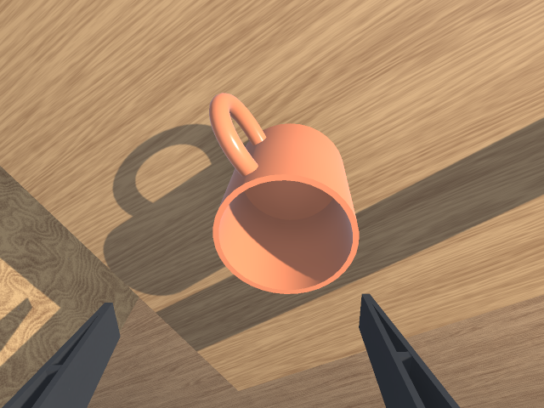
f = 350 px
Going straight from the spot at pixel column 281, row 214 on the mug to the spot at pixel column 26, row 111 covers 7.3 inches.
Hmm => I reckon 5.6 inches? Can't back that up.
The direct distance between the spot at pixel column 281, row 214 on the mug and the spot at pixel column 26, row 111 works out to 7.3 inches.
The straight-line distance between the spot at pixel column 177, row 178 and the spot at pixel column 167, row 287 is 4.3 inches.
